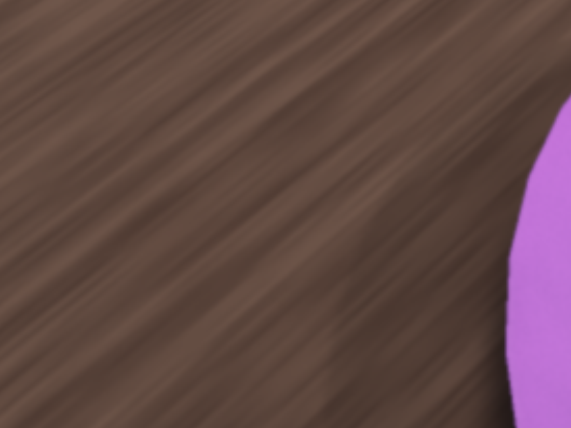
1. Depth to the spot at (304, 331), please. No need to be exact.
I'd say 20cm.
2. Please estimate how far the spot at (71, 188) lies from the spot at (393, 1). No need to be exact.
roughly 9cm
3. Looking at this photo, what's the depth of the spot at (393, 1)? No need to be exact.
The depth is 24cm.
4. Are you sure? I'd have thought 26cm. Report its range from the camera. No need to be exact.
It's roughly 24cm from the lens.
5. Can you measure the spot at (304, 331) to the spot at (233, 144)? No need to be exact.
Just about 5cm.
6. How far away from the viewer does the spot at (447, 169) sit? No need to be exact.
Approximately 22cm.
